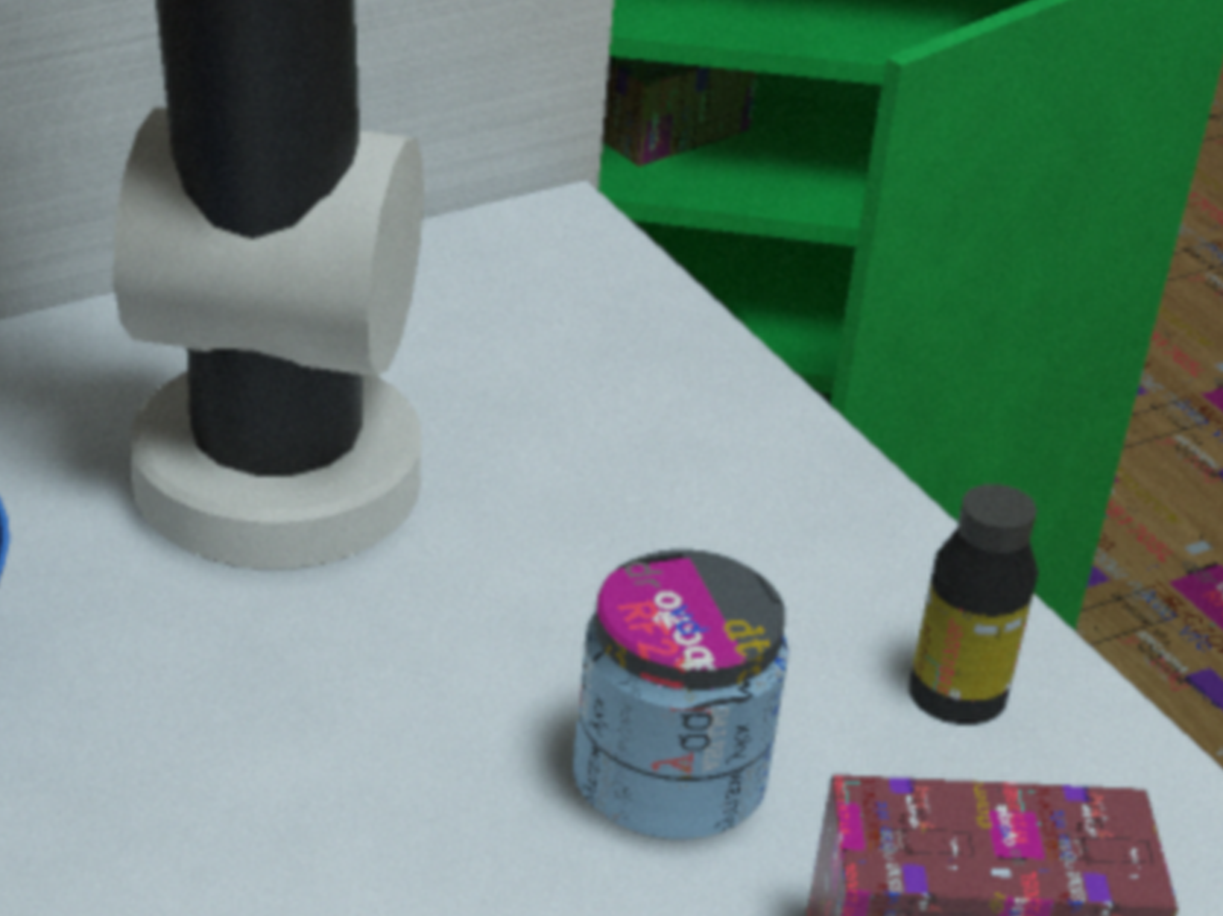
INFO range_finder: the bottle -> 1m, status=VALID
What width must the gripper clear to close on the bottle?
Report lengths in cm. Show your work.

Distance from the camera = 100.0 cm (given)
Endpoints: (929, 594), (1029, 616)
Apparent size = sqrt((1029 - 929)^2 + (616 - 594)^2) = 102 px
Focal length ≈ 2440 px
True size = distance from the camera * apparent size / focal length = 100.0 * 102 / 2440 = 4.2 cm
